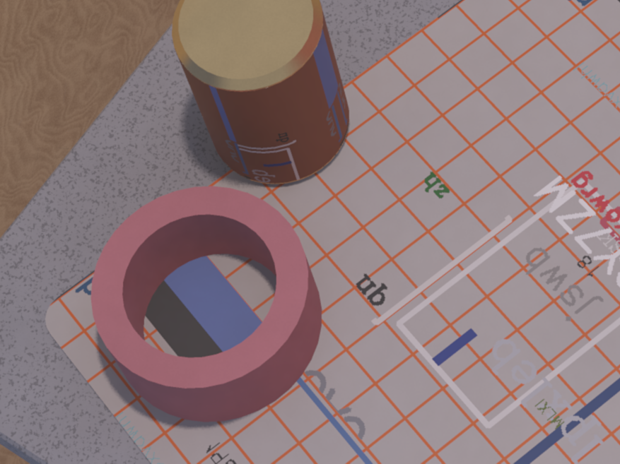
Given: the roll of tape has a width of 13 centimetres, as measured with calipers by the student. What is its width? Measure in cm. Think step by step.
True size = 13.0 cm (your figure)
No estimate is needed, so the answer is 13.0 cm.
